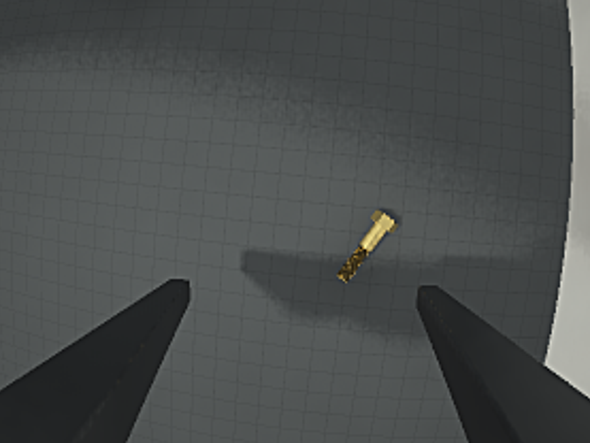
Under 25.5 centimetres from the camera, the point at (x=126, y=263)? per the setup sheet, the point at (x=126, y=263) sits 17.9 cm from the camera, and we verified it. Yes
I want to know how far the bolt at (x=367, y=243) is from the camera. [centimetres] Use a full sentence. The depth of the bolt at (x=367, y=243) is 16.3 centimetres.
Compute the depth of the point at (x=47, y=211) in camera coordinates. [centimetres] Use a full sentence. The point at (x=47, y=211) is at a depth of 18.1 centimetres.
